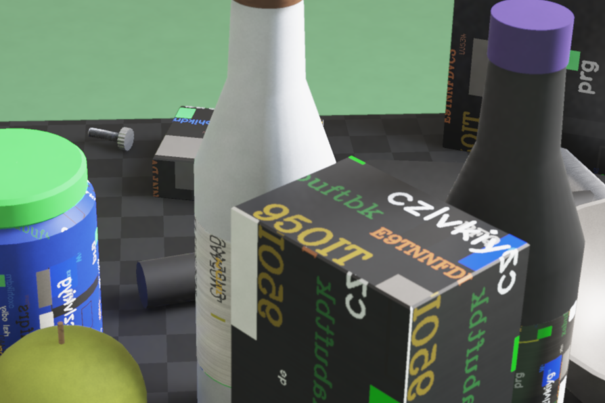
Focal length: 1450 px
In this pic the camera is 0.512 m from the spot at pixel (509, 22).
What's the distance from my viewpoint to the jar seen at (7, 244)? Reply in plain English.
That's 0.651 m.
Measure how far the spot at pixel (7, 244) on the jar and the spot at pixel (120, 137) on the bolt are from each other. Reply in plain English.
Straight line: 0.263 m.
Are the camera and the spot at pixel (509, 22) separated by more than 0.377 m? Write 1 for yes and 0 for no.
1
